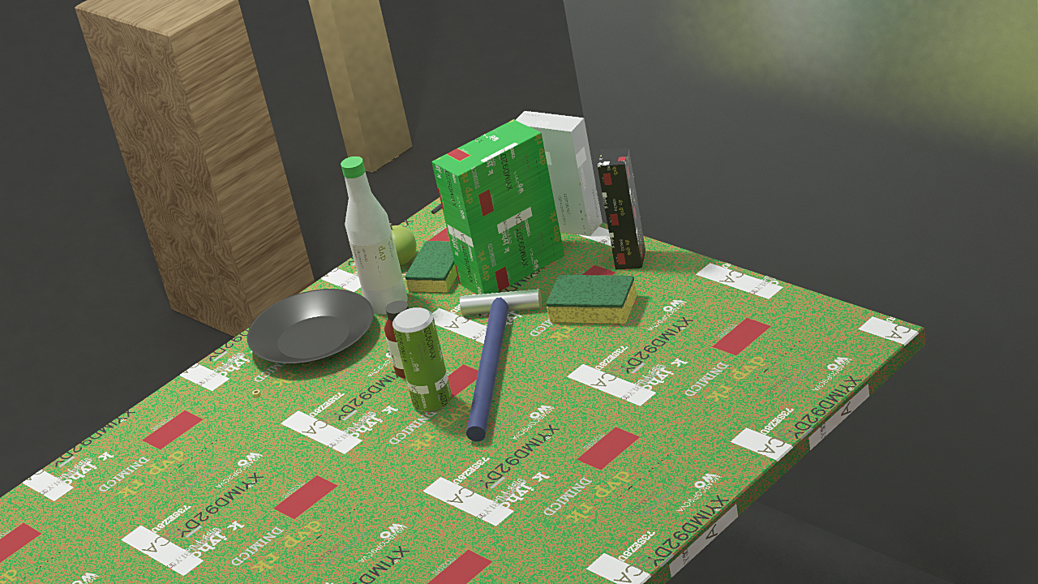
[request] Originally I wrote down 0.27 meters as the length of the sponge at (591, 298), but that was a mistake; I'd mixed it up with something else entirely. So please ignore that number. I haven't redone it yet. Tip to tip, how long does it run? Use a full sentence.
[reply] The longest visible dimension of the sponge at (591, 298) is 0.12 meters.
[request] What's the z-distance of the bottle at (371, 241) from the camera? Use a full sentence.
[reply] The distance from the camera to the bottle at (371, 241) is 2.78 meters.
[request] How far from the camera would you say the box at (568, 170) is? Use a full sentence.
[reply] The box at (568, 170) is at a depth of 2.87 meters.
